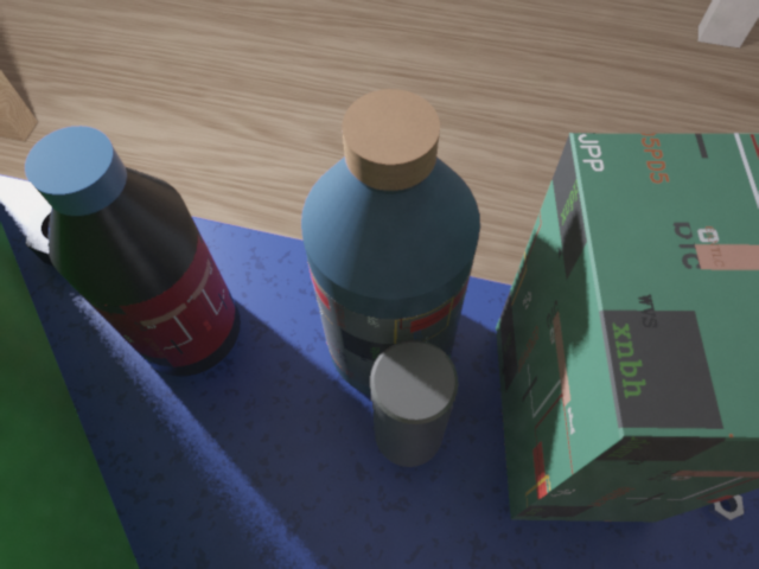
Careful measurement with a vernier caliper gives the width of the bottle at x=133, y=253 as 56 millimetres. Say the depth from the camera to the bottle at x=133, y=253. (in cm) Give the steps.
True size ≈ 5.6 cm, as given
Edges: (83, 297), (182, 198)
Apparent size = √((182 - 83)² + (297 - 198)²) = 140 px
Focal length ≈ 620 px
Distance = focal length × true size / apparent size = 620 × 5.6 / 140 = 24.8 cm
